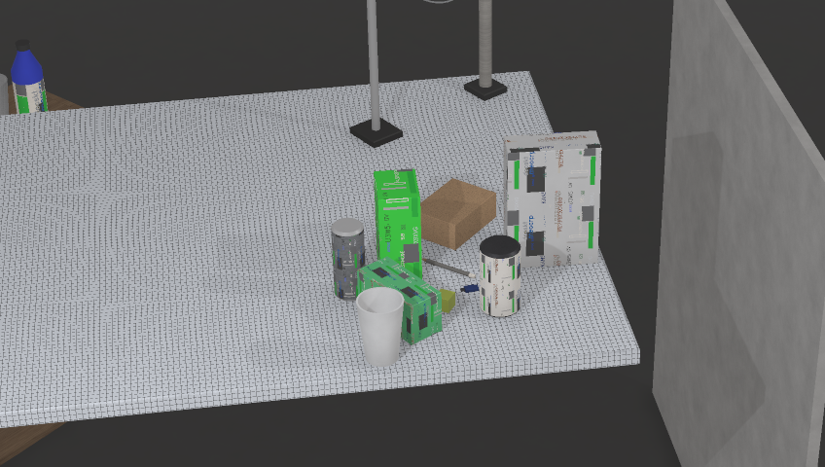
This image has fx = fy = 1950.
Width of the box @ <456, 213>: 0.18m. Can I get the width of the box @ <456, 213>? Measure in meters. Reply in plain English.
You said it's 0.18m.

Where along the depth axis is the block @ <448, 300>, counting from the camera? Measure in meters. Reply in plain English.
4.04m.

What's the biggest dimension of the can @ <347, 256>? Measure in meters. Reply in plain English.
It's 0.18m long.

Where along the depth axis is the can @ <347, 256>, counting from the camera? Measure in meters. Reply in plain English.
4.04m.

